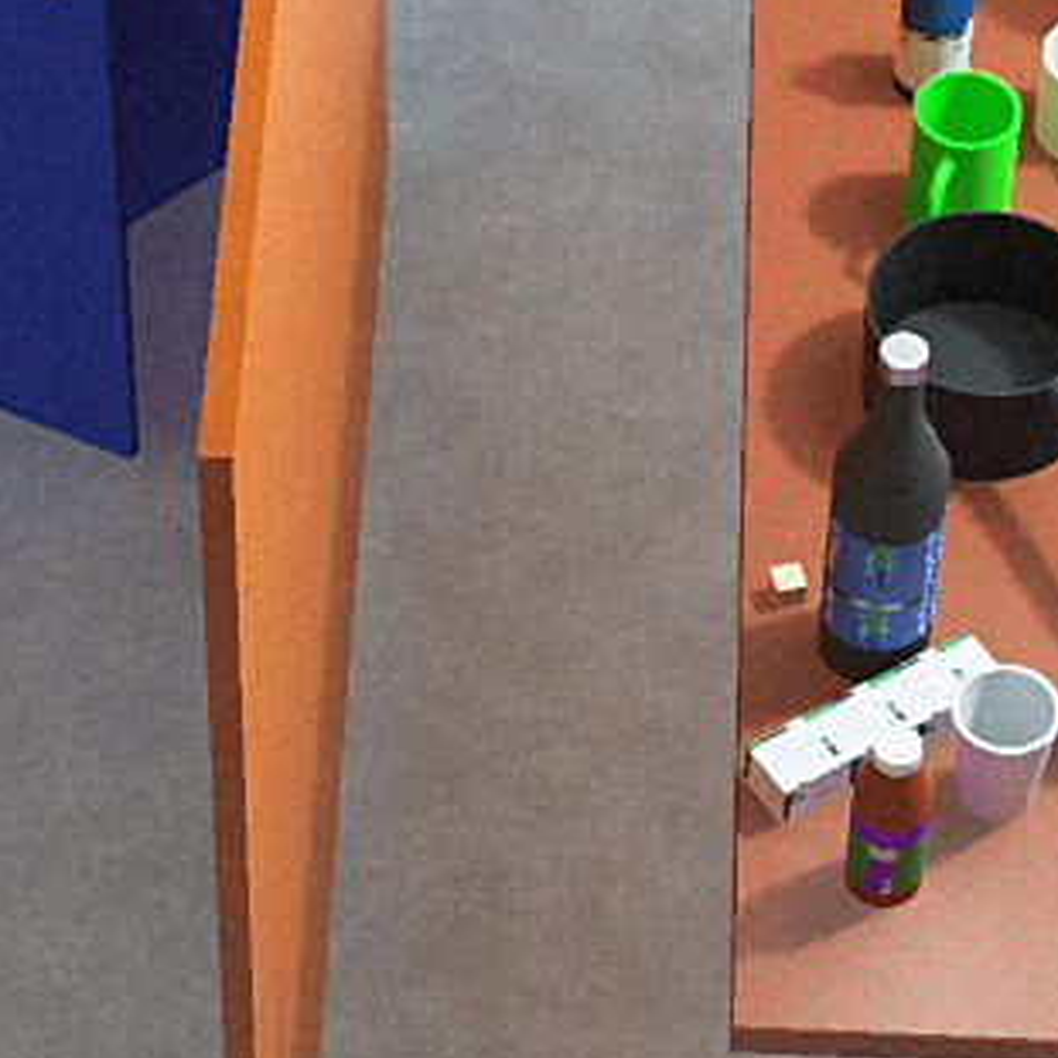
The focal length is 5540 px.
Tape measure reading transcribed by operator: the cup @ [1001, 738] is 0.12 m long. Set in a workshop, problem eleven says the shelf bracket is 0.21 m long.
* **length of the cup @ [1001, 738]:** 0.12 m
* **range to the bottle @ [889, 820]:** 4.28 m
